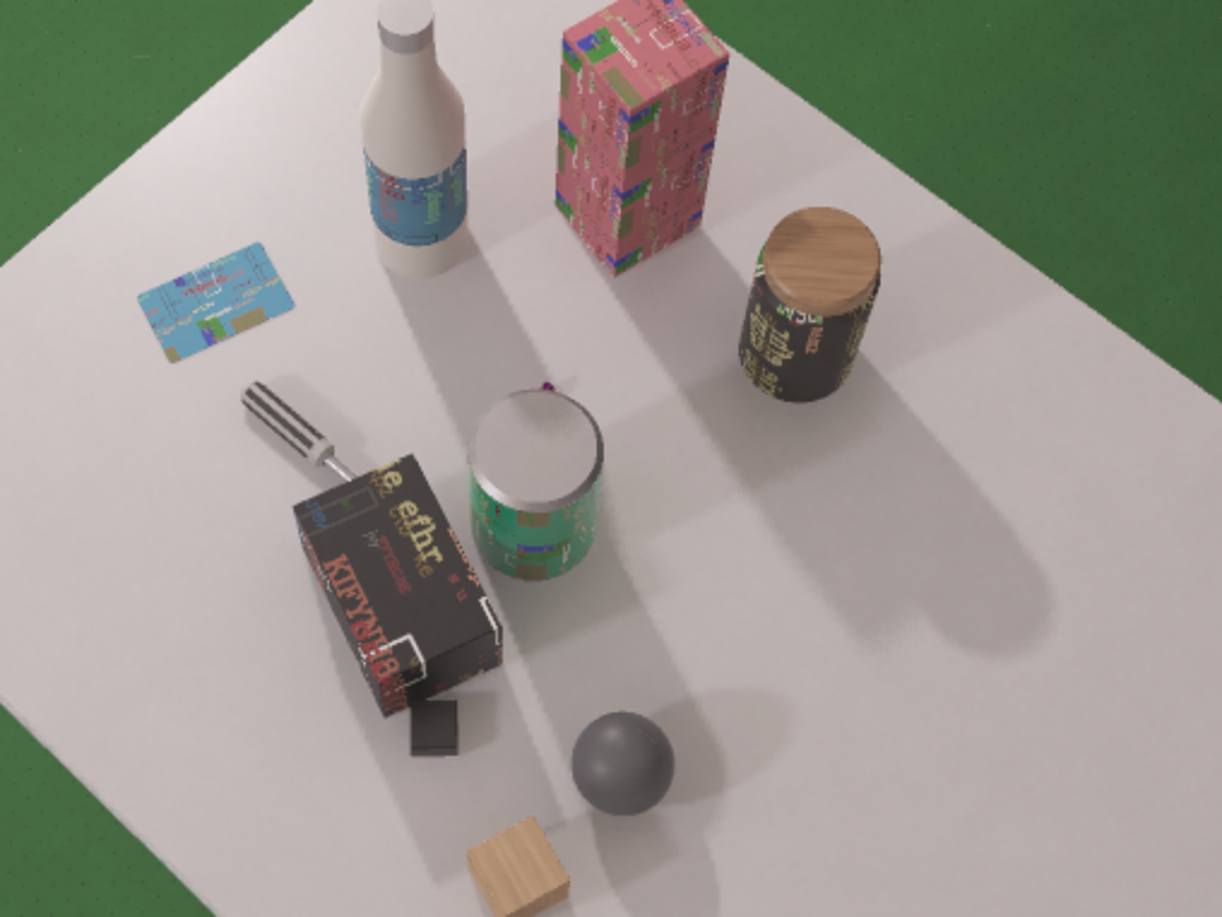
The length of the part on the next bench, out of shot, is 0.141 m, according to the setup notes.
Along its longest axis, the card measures 0.082 m.
